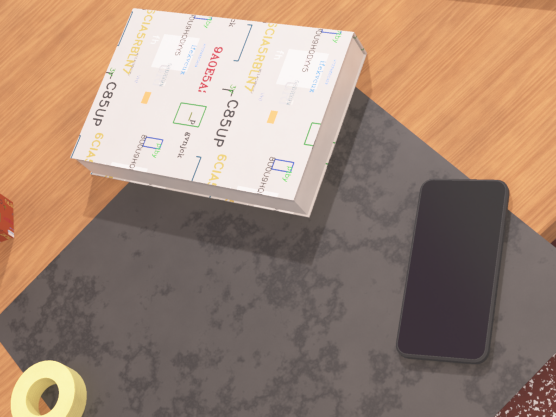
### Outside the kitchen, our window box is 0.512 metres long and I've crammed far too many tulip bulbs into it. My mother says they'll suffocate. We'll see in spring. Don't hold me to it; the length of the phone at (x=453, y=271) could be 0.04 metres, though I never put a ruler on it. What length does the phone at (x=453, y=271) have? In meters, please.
It measures roughly 0.144 metres.

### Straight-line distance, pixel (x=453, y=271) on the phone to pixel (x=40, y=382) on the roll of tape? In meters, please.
I get 0.357 metres.

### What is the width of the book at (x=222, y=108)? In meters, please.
It's about 0.158 metres across.

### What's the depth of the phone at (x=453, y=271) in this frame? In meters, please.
I'd say 0.856 metres.

